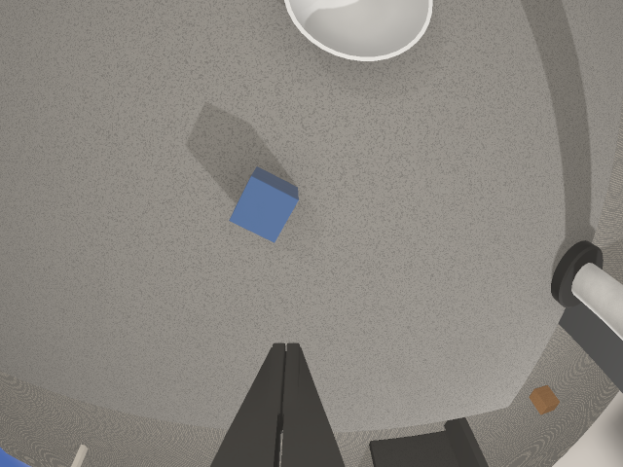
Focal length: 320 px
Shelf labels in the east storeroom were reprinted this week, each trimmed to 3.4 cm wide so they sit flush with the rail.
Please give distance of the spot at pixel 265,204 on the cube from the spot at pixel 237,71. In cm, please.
10.6 cm
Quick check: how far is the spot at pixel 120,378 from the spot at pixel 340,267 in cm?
32.3 cm
